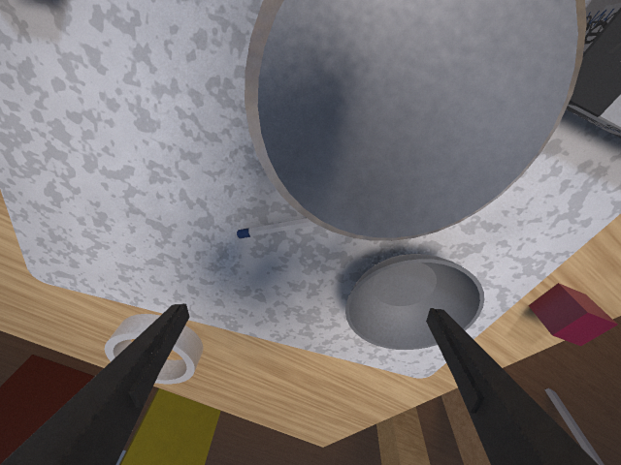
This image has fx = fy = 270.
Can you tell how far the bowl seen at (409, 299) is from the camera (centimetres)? 24.1 cm
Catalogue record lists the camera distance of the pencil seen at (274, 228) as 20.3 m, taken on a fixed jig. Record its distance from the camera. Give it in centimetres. Roughly 20.3 cm. The 20.3 m figure must have the wrong number or unit.
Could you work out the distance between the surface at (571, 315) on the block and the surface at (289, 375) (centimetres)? 28.1 cm
